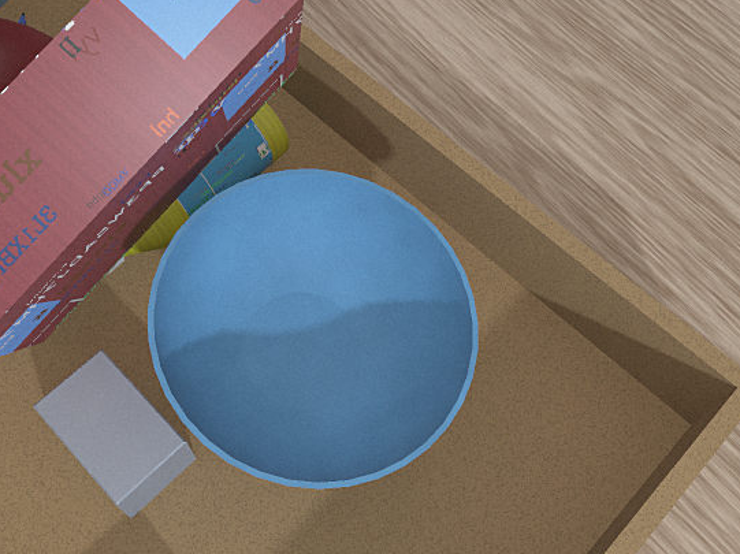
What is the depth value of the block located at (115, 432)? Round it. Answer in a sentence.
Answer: Seen from the camera, the block located at (115, 432) lies at a depth of 20 inches.
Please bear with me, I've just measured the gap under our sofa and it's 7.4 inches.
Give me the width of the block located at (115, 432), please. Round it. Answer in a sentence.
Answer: The true width of the block located at (115, 432) is 2 inches.
